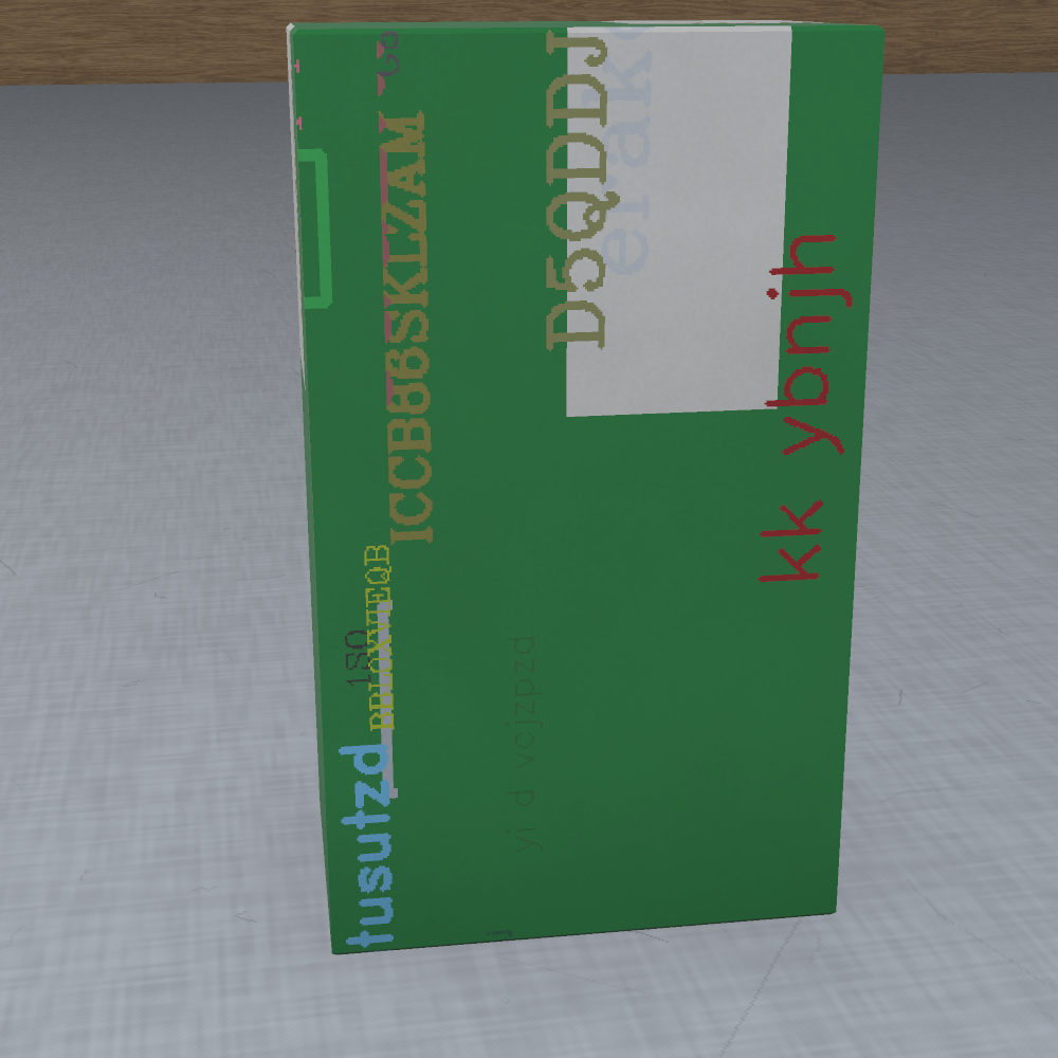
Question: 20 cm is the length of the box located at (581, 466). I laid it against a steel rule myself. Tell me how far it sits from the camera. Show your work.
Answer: Actual size ≈ 20.0 cm (from the question)
Endpoints: (586, 22), (591, 934)
Size in pixels = √((591 - 586)² + (934 - 22)²) = 912 px
Focal length ≈ 1730 px
Depth = focal length × actual size / size in pixels = 1730 × 20.0 / 912 = 37.9 cm
